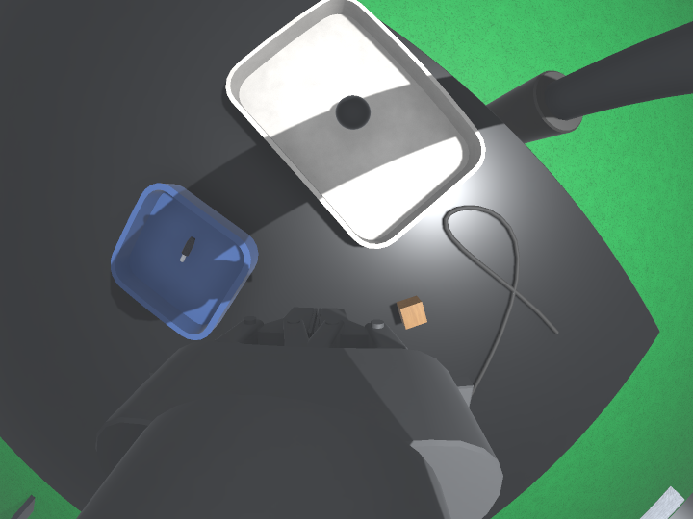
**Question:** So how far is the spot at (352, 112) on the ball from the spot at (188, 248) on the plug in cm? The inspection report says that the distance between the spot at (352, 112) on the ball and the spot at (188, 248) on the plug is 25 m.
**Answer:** It looks closer to 25.1 centimeters, so I'd double-check that 25 m.

